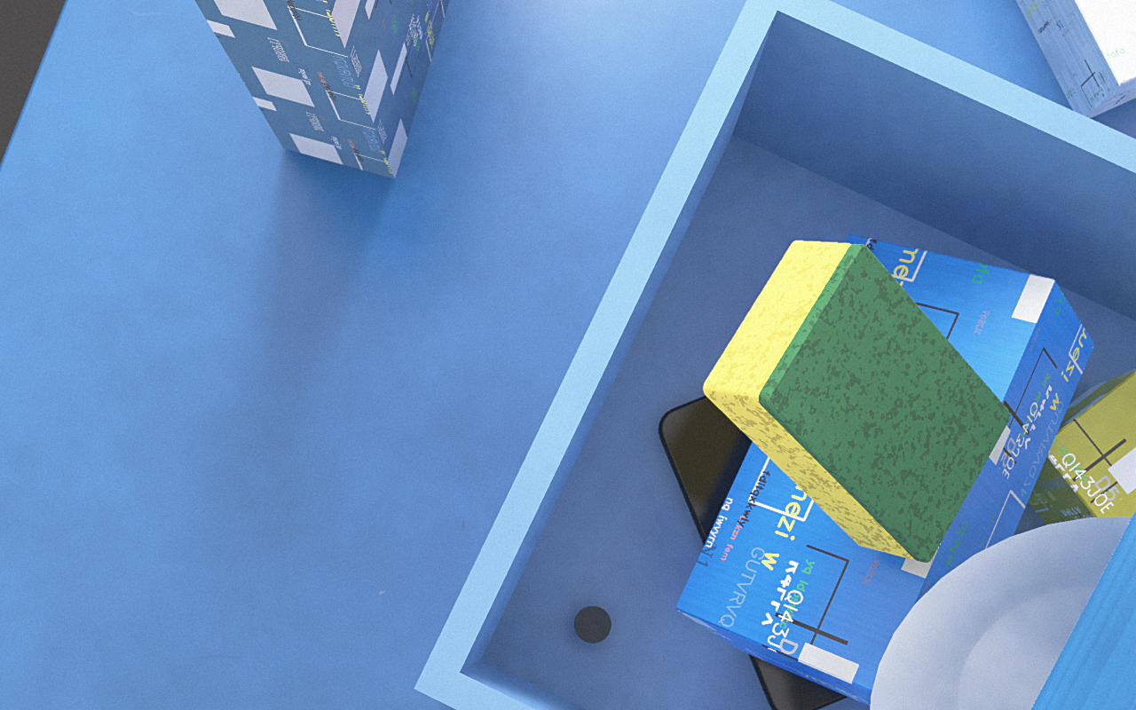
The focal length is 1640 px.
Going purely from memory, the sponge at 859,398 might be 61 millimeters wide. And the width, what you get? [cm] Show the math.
Depth: about 60.4 cm
Endpoints: (788, 476), (935, 326)
Apparent size = sqrt((935 - 788)^2 + (476 - 326)^2) = 210 px
Actual size = depth * apparent size / focal length = 60.4 * 210 / 1640 = 7.7 cm
